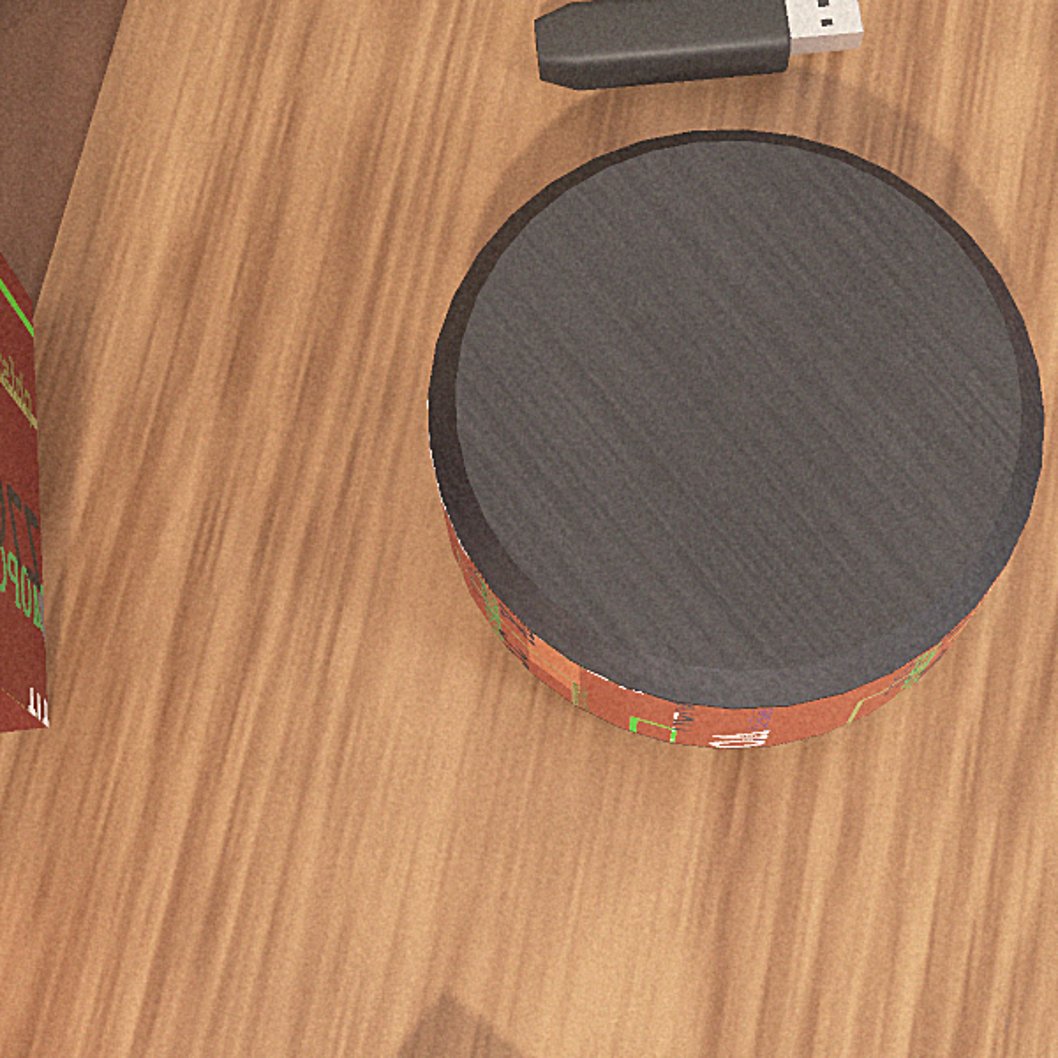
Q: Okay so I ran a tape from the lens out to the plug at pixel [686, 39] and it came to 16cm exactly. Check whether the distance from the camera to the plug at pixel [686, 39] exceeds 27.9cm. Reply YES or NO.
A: NO
